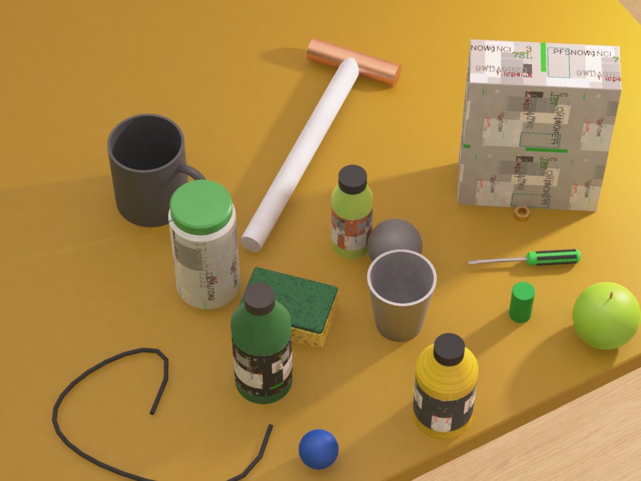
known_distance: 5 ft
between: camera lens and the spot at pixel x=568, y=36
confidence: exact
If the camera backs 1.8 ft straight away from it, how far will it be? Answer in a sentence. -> Going by the figure you gave, it's 6.8 ft.
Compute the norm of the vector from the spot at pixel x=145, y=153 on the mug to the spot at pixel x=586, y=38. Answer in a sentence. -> Taking depth into account, the spot at pixel x=145, y=153 on the mug and the spot at pixel x=586, y=38 are 1.4 ft apart.
